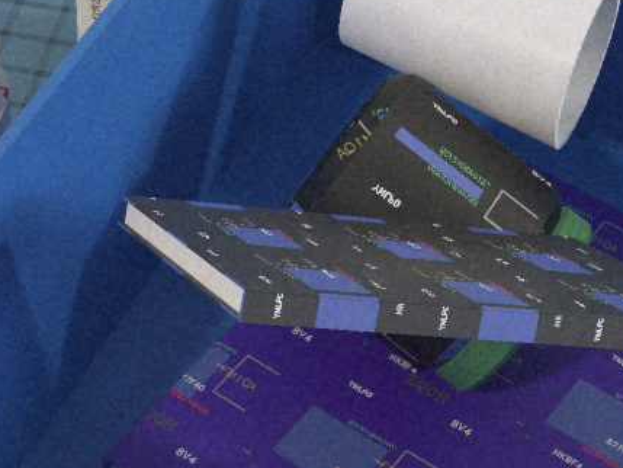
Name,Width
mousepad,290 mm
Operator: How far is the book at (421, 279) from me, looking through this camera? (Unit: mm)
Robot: Roughly 661 millimetres.
